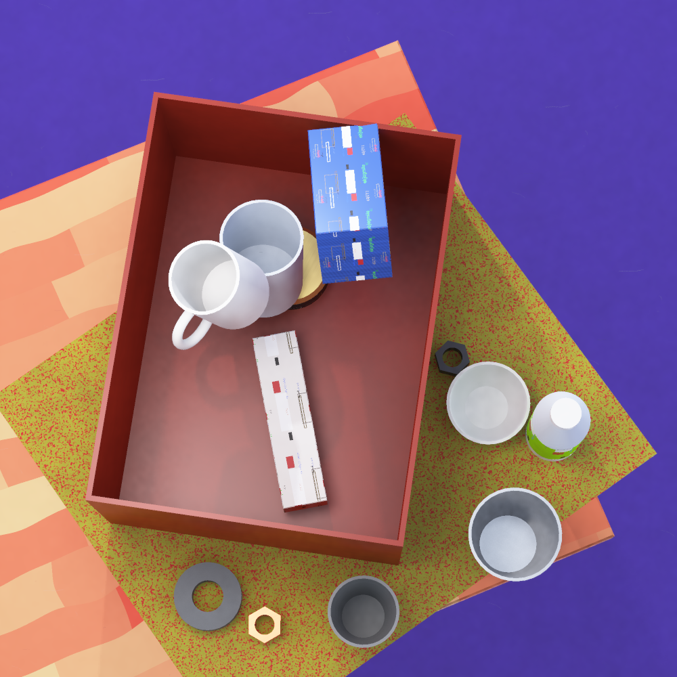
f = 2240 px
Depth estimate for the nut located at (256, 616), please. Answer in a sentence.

I'd say 7 ft.

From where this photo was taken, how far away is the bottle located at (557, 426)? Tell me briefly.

Roughly 7 ft from the viewpoint.

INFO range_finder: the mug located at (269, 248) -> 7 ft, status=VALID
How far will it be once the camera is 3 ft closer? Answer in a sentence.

Going by the figure you gave, it's 4 ft.

